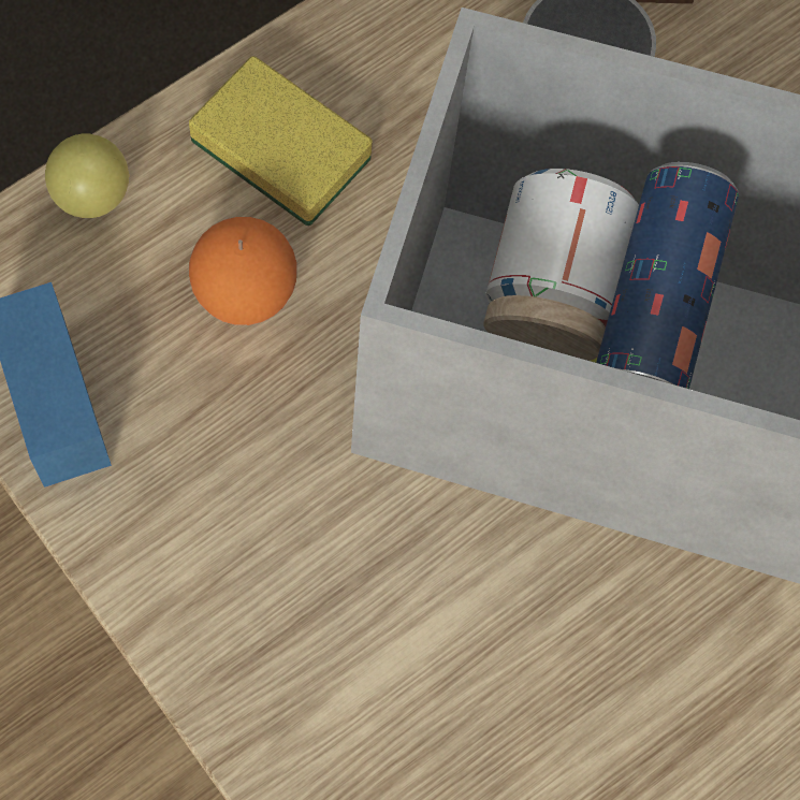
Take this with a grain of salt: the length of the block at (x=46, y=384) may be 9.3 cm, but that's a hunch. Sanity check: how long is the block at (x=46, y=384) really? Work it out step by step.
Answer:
Depth ≈ 104.3 cm
Edges: (16, 293), (75, 476)
Size in pixels = sqrt((75 - 16)^2 + (476 - 293)^2) = 192 px
Focal length ≈ 1630 px
Actual size = depth * size in pixels / focal length = 104.3 * 192 / 1630 = 12.3 cm
